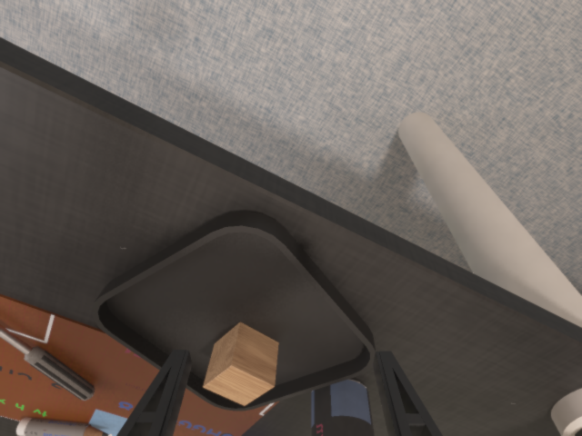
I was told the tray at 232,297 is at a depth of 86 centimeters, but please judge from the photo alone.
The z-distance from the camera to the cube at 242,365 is 25 centimeters.
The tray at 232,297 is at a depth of 26 centimeters.
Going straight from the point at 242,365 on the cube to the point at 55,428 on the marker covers 28 centimeters.
